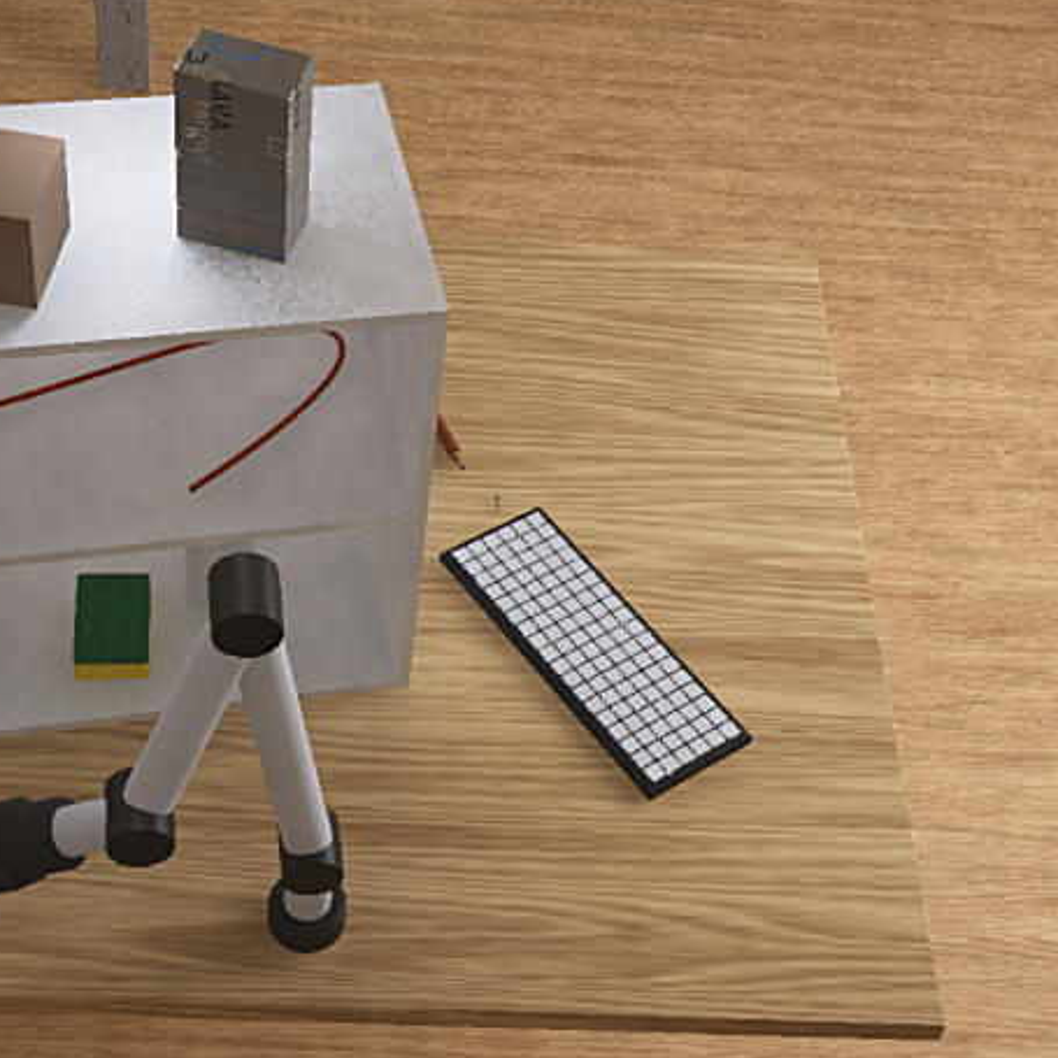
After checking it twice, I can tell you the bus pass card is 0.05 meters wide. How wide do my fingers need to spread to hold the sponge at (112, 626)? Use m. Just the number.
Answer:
0.07
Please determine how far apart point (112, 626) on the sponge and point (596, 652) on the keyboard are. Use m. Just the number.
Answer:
0.48
